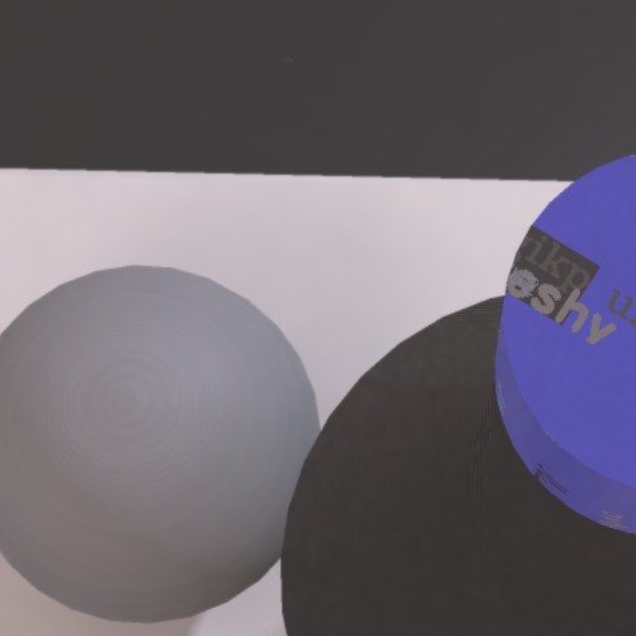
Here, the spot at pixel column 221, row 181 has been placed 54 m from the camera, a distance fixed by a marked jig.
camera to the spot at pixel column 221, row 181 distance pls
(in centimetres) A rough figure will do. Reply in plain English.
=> That 54 m doesn't fit this picture. I'd estimate 54 cm.
